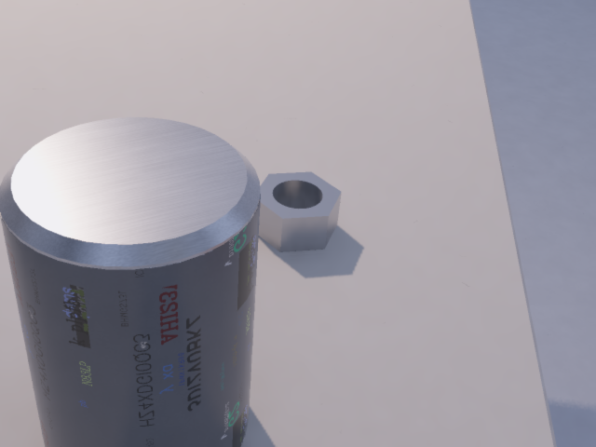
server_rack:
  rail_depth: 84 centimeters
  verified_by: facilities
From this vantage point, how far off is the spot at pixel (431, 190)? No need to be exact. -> I'd say 43 centimeters.
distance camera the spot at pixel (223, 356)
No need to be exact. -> Its depth is about 23 centimeters.
